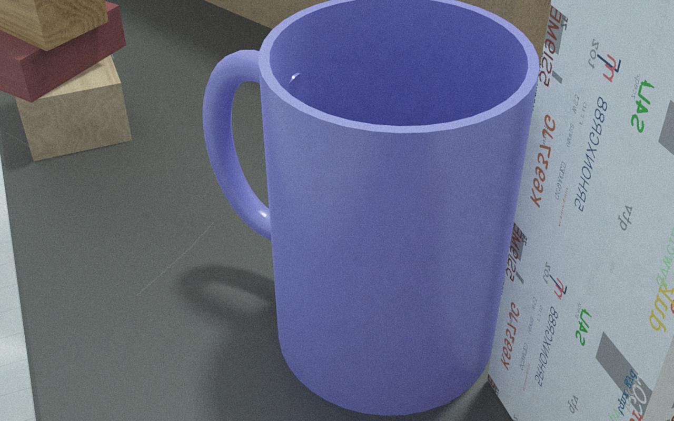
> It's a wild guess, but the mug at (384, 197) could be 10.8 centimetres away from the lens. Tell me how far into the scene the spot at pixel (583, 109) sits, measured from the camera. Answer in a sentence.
It's about 19.7 centimetres away.
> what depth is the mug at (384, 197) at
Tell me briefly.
22 centimetres.
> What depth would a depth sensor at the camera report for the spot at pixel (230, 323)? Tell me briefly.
31 centimetres.
